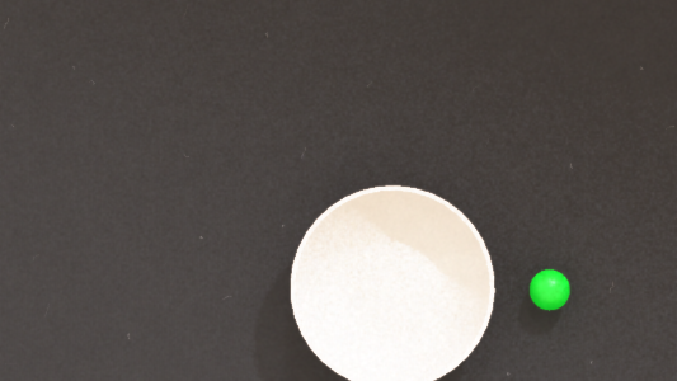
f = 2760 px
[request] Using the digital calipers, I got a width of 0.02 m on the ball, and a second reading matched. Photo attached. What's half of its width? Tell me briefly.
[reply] That would be 0.01 m.
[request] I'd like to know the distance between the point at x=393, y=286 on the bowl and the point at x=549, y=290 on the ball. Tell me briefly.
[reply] Straight line: 0.08 m.
